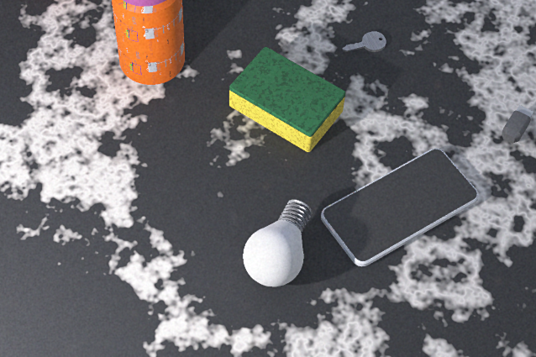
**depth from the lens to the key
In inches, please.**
47.8 inches

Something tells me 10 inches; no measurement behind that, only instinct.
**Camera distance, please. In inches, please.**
47.8 inches

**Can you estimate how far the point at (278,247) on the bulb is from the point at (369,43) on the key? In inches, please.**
11.7 inches

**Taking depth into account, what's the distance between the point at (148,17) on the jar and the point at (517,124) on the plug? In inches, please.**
15.1 inches

